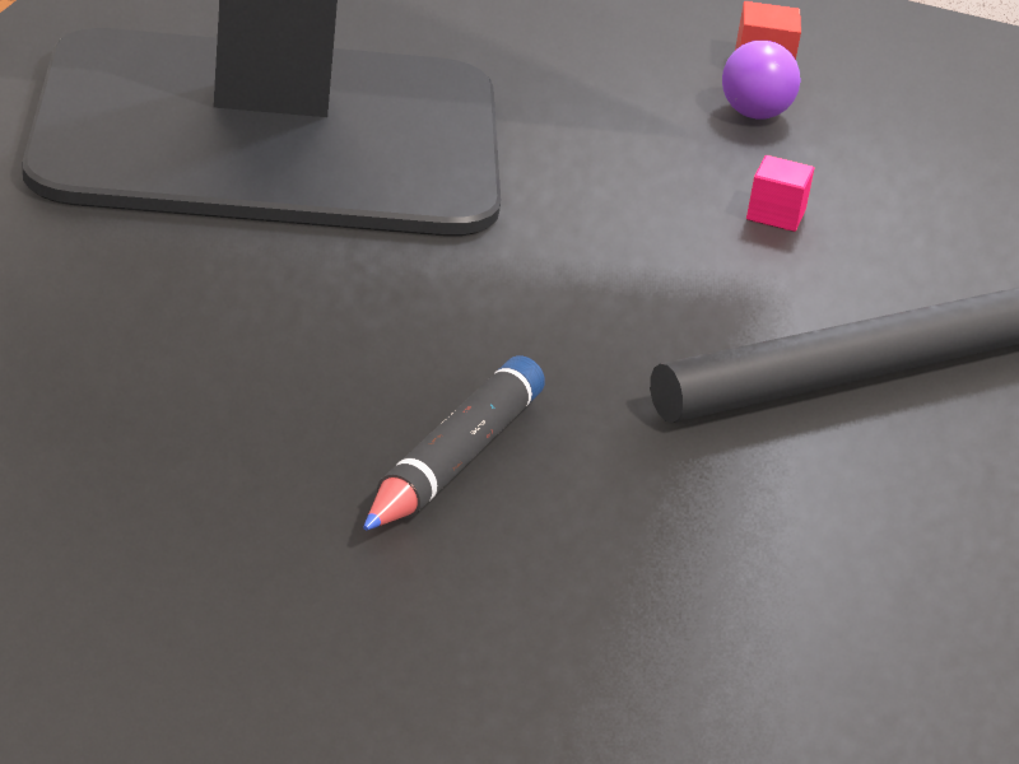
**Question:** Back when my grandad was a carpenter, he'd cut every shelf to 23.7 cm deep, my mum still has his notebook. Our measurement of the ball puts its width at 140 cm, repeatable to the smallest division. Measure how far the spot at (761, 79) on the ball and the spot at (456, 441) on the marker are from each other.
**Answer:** 36.3 cm.

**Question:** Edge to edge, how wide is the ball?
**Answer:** That 140 cm doesn't fit this picture. I'd estimate 3.8 cm.

